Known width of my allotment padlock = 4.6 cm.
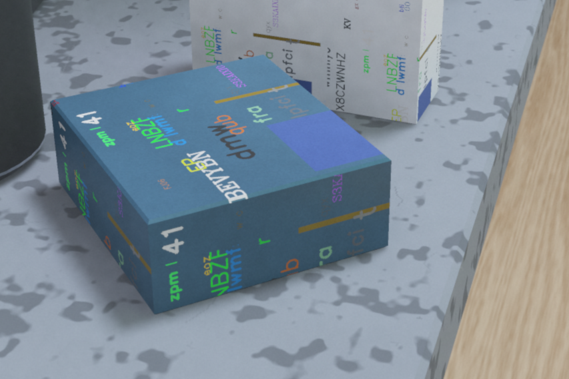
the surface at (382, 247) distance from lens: 35.8 cm
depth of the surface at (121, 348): 32 cm
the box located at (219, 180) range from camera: 33.4 cm
